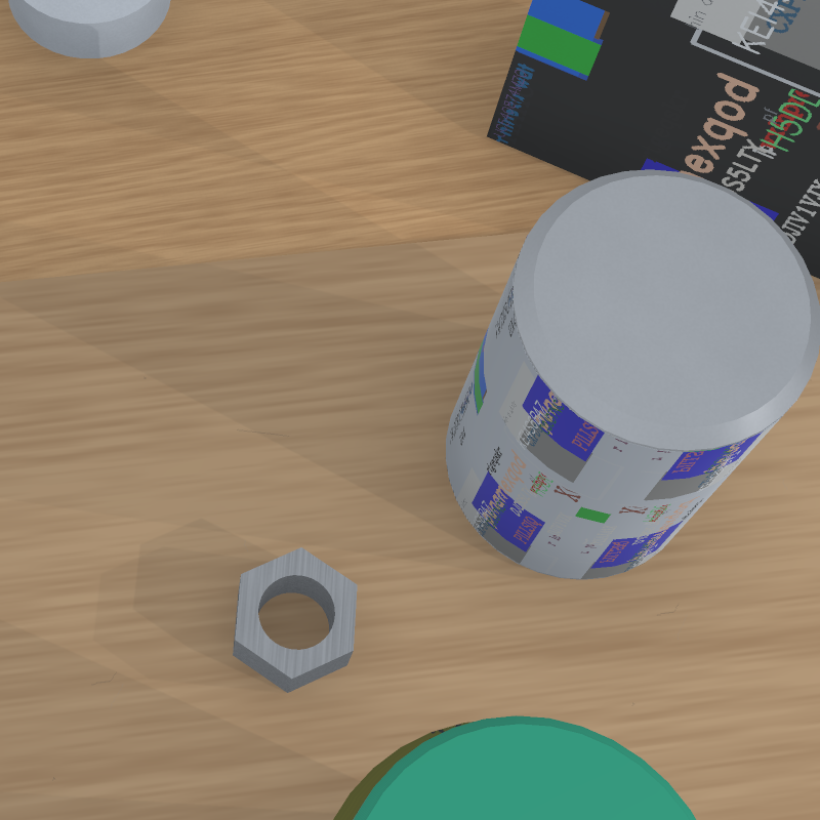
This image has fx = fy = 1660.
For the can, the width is 7.2 centimeters.
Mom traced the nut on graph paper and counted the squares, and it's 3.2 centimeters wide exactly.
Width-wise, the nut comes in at 3.2 centimeters.
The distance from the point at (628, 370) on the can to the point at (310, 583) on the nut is 12 centimeters.
